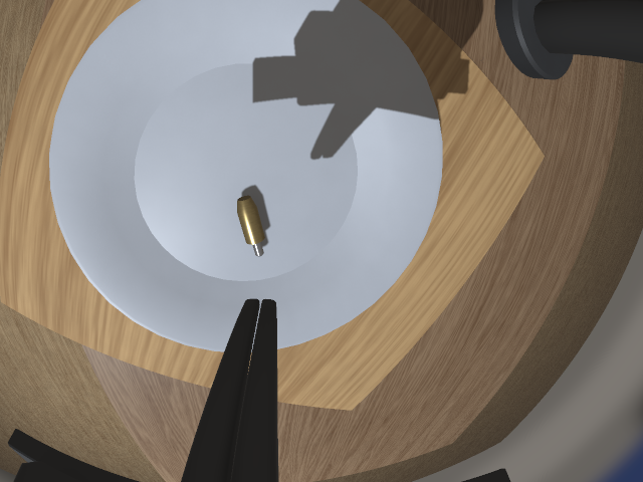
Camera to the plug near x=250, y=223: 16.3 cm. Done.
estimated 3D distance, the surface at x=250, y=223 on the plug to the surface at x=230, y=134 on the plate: 5.1 cm.
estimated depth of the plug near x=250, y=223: 16.3 cm.
